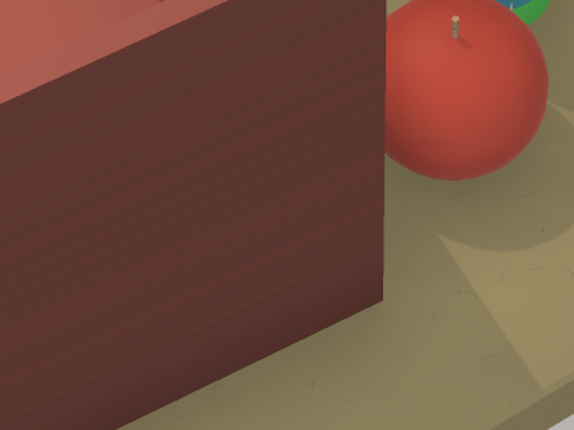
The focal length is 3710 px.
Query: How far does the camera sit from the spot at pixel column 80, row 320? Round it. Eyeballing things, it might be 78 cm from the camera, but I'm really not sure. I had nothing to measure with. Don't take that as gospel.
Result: about 121 cm
